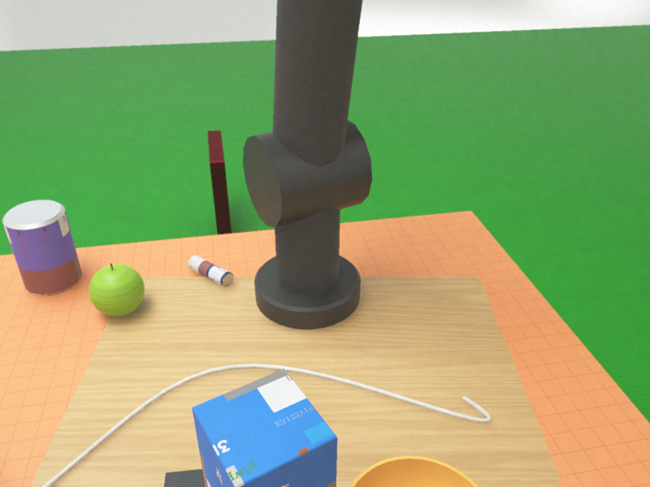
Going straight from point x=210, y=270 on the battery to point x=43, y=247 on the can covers 212 millimeters.
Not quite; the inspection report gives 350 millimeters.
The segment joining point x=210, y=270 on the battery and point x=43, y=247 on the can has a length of 350 millimeters.
